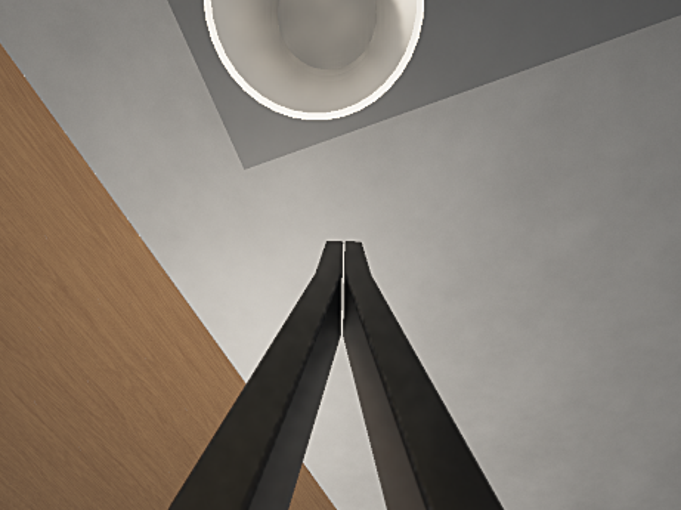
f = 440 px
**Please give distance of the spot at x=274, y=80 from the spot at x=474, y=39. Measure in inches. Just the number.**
5.1

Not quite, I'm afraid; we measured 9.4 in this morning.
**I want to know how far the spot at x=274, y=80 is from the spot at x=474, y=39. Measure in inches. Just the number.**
9.4

